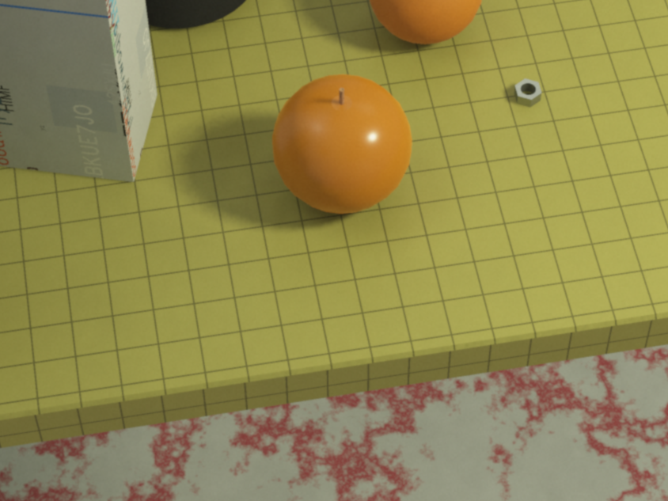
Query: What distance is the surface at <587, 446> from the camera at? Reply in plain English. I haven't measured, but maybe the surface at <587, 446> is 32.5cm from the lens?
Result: The z-distance from the camera to the surface at <587, 446> is 186.7cm.
